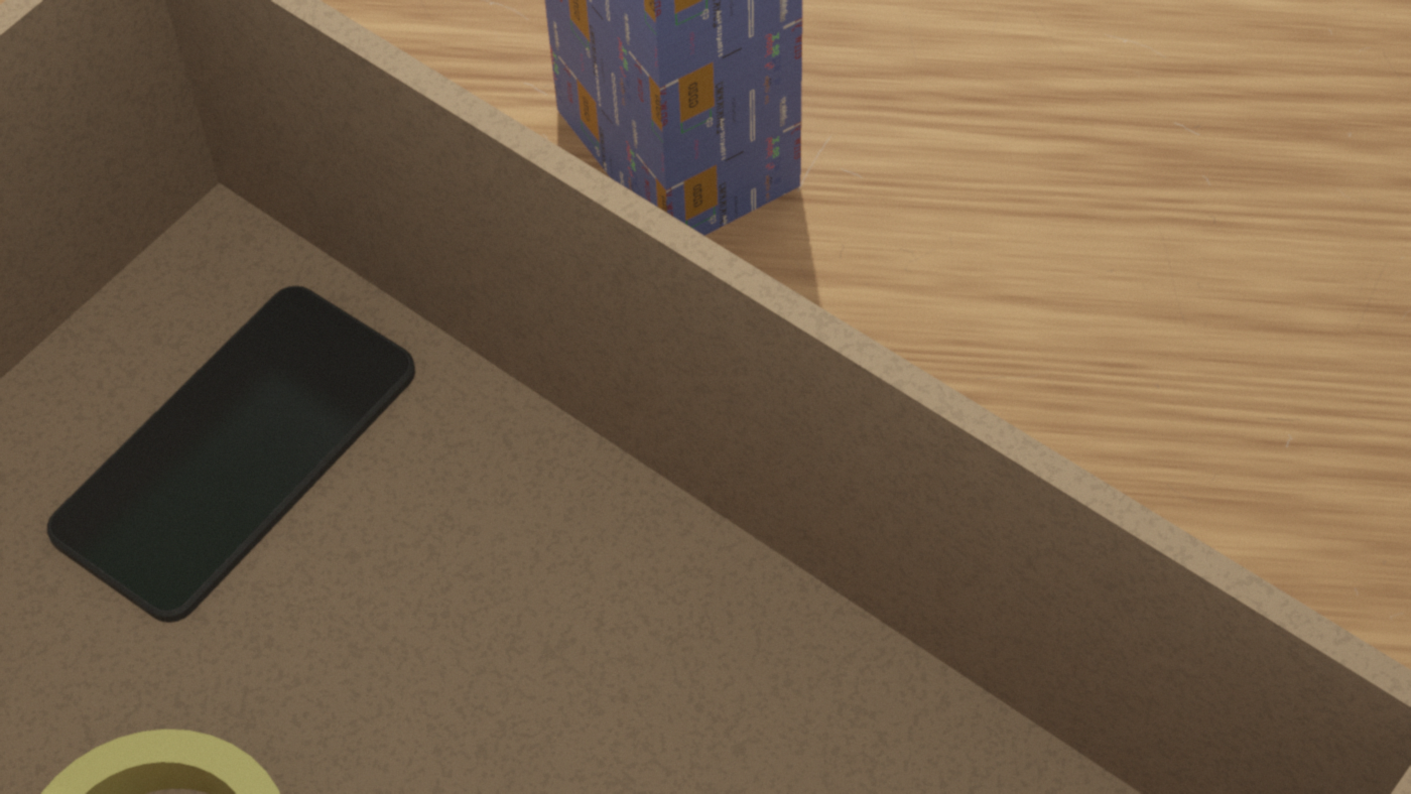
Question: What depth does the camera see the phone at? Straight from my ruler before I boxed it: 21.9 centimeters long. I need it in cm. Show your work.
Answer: Real span = 21.9 cm (given)
Edge pixels: (103, 582), (362, 322)
Apparent span = sqrt((362 - 103)^2 + (582 - 322)^2) = 367 px
Focal length: about 2520 px
Depth = focal length * real span / apparent span = 2520 * 21.9 / 367 = 150.4 cm
